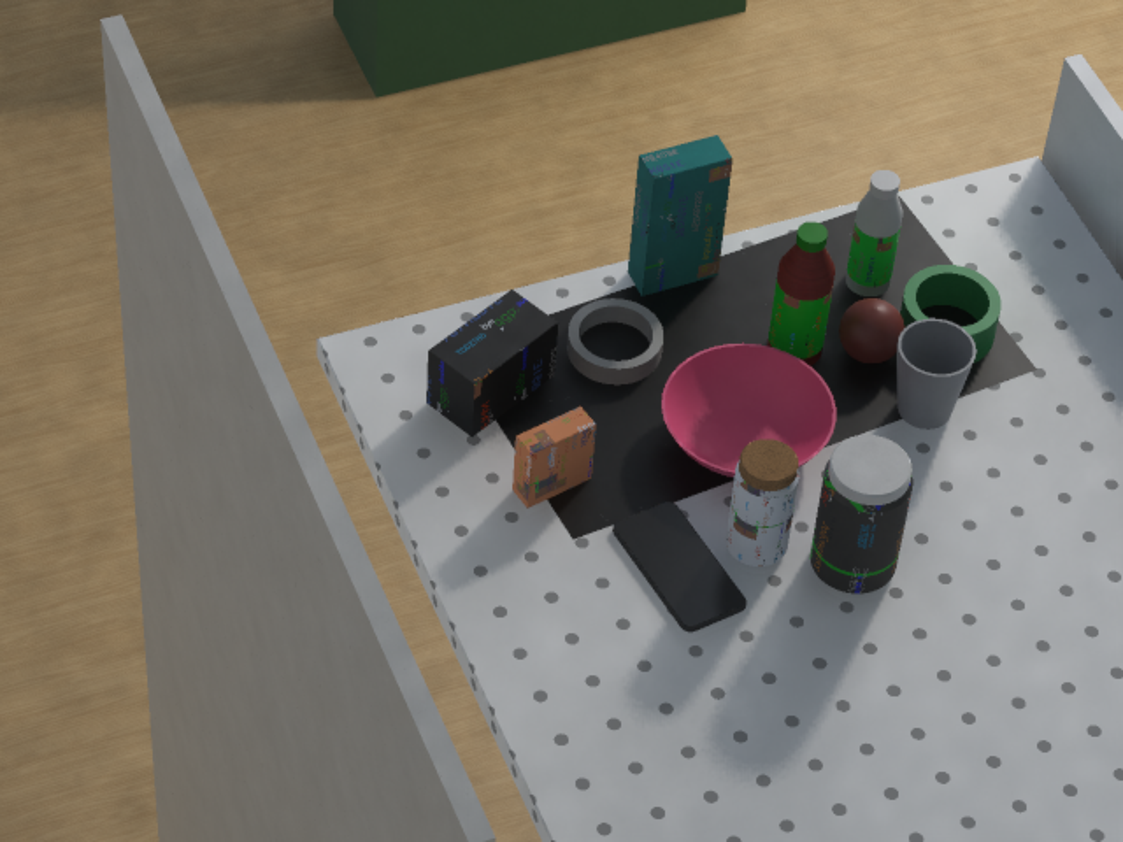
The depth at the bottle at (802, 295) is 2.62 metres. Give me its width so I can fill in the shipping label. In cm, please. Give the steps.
Depth = 262.0 cm (as stated)
Edges: (777, 288), (831, 296)
Span in the image = √((831 − 777)² + (296 − 288)²) = 55 px
Focal length ≈ 3320 px
Real span = depth × span in the image ÷ focal length = 262.0 × 55 ÷ 3320 = 4.3 cm
